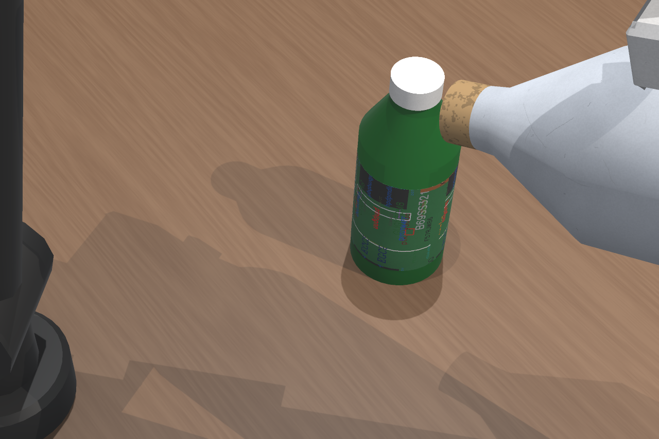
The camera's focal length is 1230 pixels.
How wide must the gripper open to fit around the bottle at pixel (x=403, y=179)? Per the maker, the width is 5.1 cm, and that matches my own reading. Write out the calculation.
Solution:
Physical size = 5.1 cm (your figure)
There's nothing to calculate: the width is 5.1 cm.
